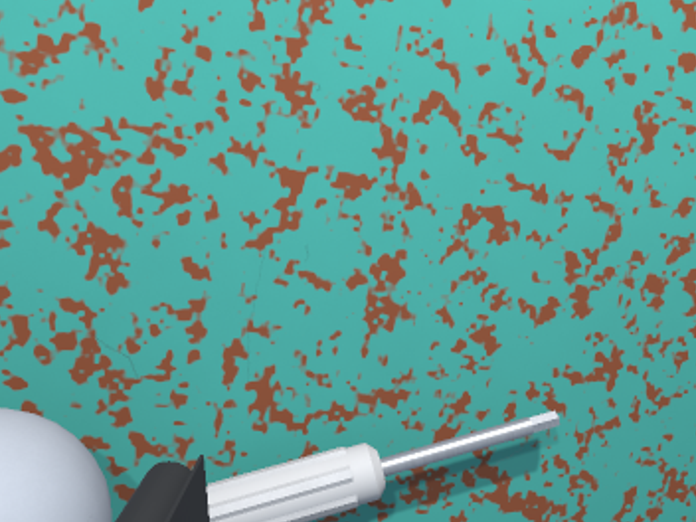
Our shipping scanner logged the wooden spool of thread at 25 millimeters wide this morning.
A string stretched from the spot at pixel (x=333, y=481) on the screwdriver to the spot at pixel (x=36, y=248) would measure 112 millimeters.
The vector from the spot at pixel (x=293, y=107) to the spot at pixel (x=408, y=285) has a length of 68 millimeters.
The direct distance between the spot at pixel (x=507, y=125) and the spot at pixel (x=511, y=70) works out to 17 millimeters.
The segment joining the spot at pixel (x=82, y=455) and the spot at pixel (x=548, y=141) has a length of 167 millimeters.
